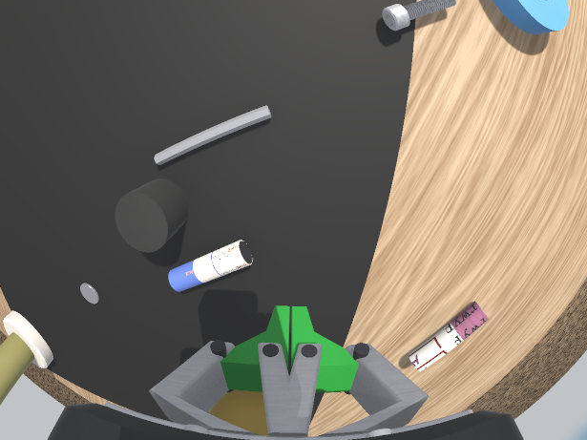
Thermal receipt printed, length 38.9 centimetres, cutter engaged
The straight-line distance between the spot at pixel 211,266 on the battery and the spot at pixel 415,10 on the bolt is 16.4 centimetres.
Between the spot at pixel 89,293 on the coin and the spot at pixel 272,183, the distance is 17.3 centimetres.
